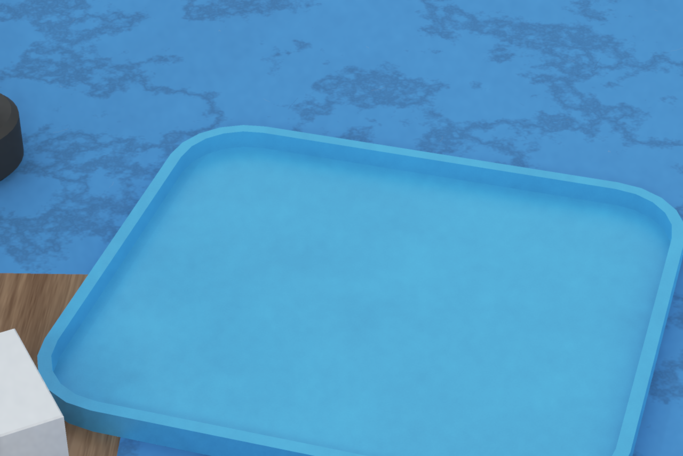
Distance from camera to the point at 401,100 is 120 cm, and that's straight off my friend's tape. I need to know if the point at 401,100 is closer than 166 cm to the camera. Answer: yes
